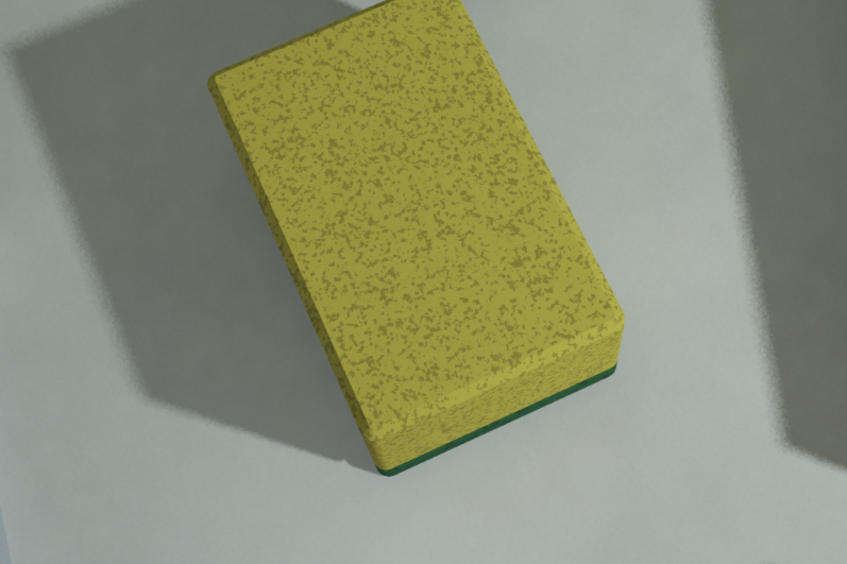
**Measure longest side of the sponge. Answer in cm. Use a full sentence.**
The longest visible dimension of the sponge is 9cm.

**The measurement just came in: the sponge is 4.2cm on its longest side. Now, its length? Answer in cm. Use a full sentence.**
The true length of the sponge, not its pixel size, is 4.2cm.

